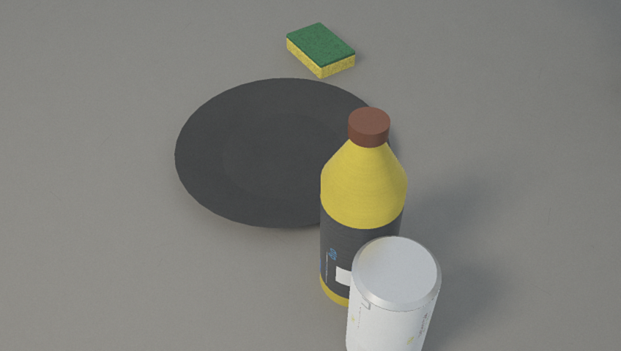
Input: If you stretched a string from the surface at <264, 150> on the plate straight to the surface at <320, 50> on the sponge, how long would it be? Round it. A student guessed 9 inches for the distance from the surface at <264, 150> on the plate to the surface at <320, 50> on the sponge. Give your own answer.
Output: 7 inches
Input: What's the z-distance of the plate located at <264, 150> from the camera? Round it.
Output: 26 inches
